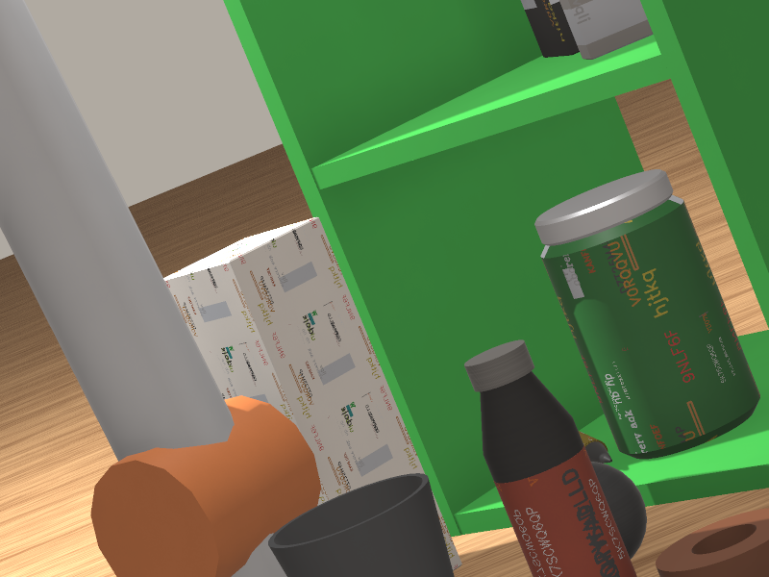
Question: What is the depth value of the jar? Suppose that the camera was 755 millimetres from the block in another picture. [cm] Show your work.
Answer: Physical span: about 8.3 cm
Opposite edges: (577, 344), (717, 288)
Apparent span = sqrt((717 - 577)^2 + (344 - 288)^2) = 151 px
Focal length: about 2500 px
Distance from the camera = focal length * physical span / apparent span = 2500 * 8.3 / 151 = 137.4 cm
